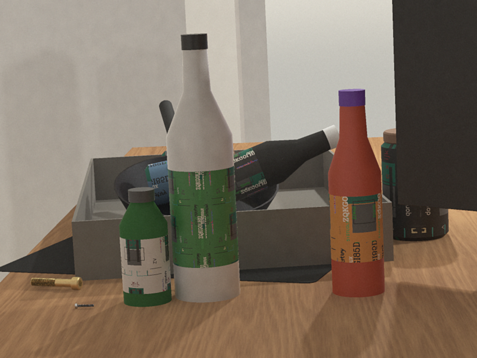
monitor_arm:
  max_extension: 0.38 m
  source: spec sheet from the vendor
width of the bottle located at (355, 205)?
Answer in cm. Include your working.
Depth: about 143.5 cm
Edge pixels: (329, 194), (381, 192)
Size in pixels = sqrt((381 - 329)^2 + (194 - 192)^2) = 52 px
Focal length: about 1280 px
True size = depth * size in pixels / focal length = 143.5 * 52 / 1280 = 5.8 cm
